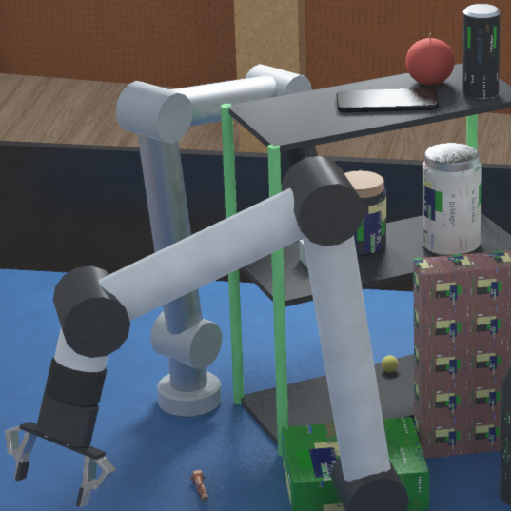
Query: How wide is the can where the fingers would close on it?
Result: Approximately 5 cm.
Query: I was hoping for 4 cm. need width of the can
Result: Around 5 cm, I'd say.
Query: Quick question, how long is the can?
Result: Around 14 cm, longest side.
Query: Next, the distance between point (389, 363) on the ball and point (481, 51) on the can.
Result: approx 56 cm
